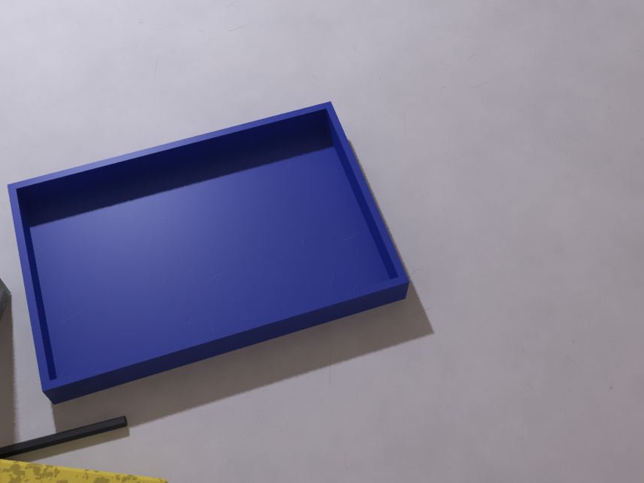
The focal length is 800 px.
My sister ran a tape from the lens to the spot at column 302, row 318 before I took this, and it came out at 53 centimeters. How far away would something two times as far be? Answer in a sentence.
It works out to 106 centimeters.
